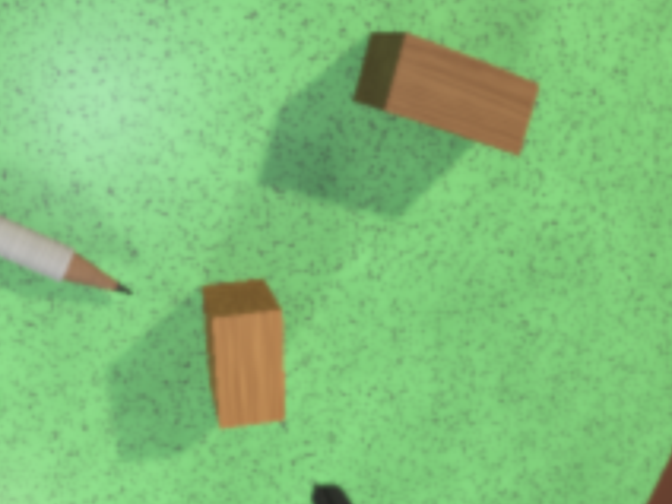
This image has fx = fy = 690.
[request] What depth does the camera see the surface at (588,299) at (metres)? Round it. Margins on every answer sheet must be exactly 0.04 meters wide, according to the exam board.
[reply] Close to 0.43 meters.
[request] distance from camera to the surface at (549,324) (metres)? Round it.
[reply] 0.42 meters or so.
